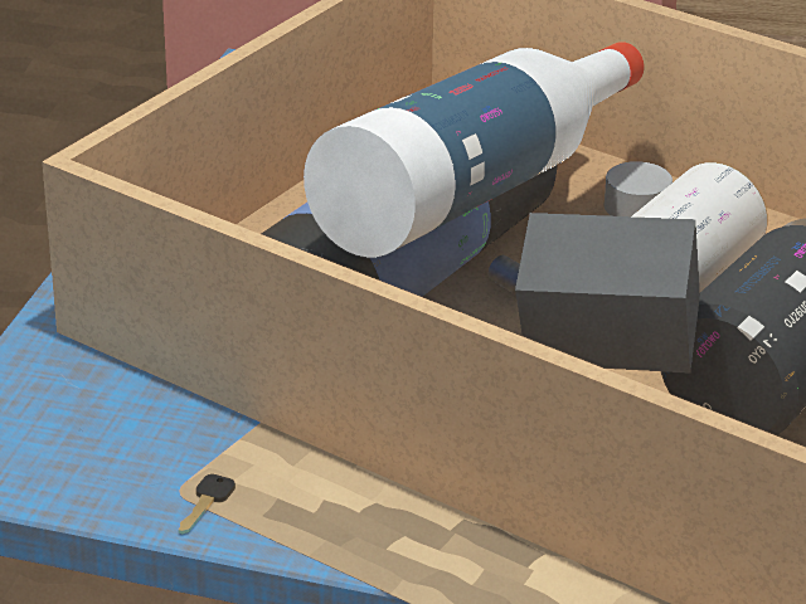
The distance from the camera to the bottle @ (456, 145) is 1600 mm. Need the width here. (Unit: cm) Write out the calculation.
Depth ≈ 160.0 cm (your figure)
Edge pixels: (448, 78), (505, 192)
Apparent size = √((505 - 448)² + (192 - 78)²) = 127 px
Focal length ≈ 2250 px
Real size = depth · apparent size / focal length = 160.0 · 127 / 2250 = 9.0 cm
